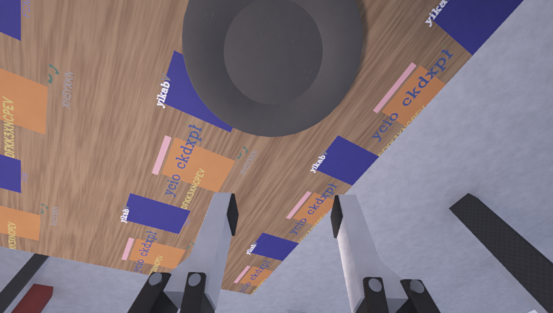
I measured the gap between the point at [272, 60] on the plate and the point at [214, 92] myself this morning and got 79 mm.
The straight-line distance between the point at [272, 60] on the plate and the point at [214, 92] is 79 mm.
